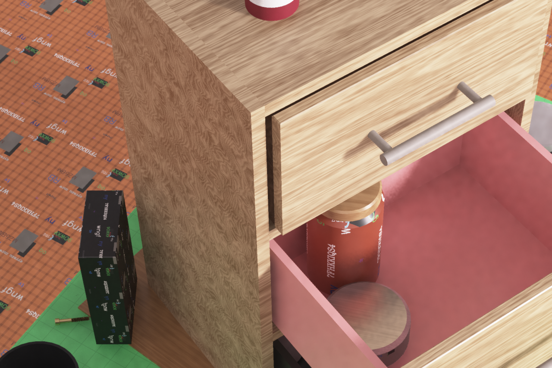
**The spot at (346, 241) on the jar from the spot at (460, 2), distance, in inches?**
about 10 in

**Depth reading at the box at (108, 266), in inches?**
about 55.6 in

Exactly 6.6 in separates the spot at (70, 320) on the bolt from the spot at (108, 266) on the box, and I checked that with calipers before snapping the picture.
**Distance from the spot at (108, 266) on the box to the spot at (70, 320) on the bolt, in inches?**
6.6 in

